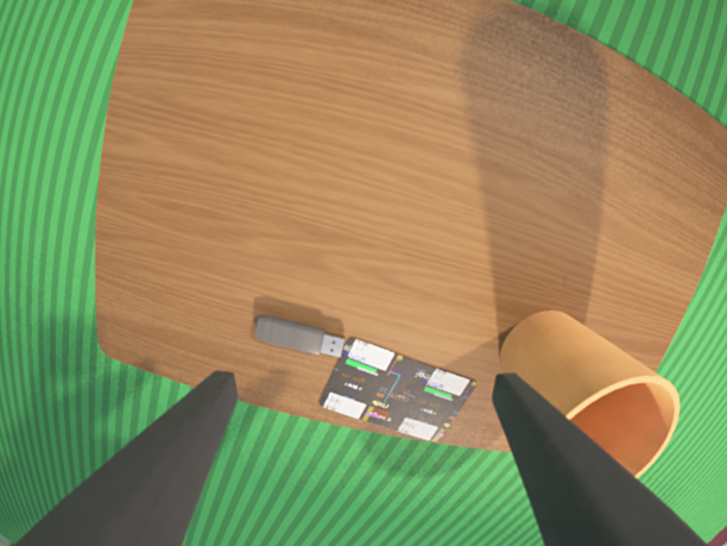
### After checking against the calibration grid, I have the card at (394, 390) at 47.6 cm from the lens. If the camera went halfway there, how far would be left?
23.8 cm

